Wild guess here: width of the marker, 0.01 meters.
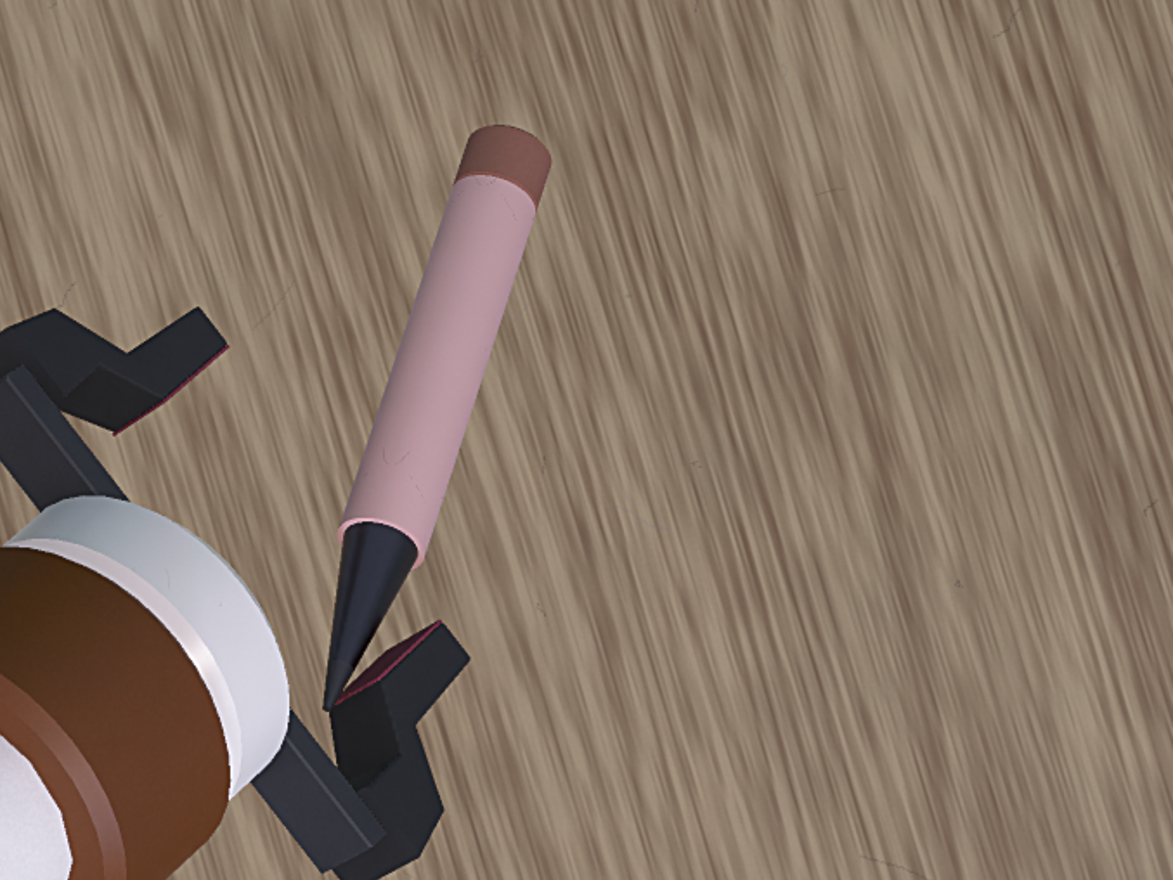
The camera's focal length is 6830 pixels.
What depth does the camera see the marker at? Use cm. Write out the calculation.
True span ≈ 1.8 cm
Endpoints: (379, 405), (463, 433)
Span in the image = sqrt((463 - 379)^2 + (433 - 405)^2) = 89 px
Distance = focal length * true span / span in the image = 6830 * 1.8 / 89 = 138.1 cm
